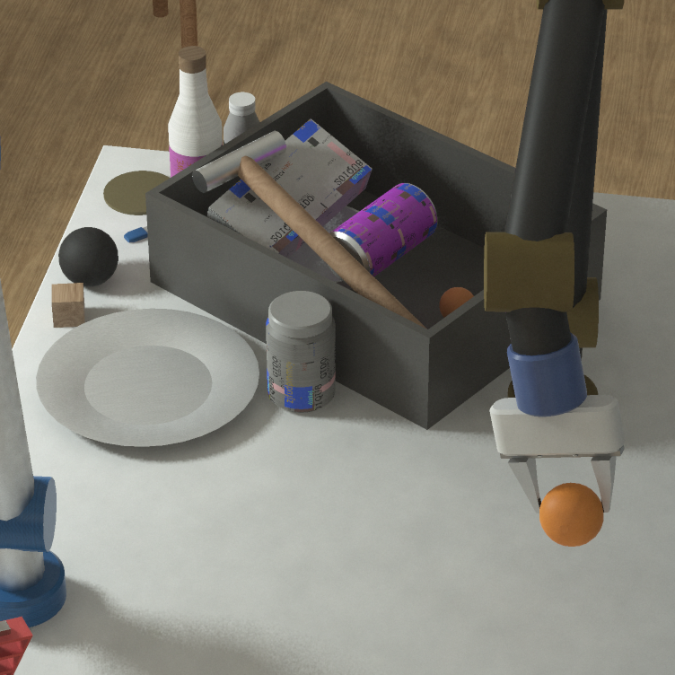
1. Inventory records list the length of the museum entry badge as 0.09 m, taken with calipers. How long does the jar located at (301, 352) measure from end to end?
0.13 m
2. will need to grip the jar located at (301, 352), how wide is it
0.07 m
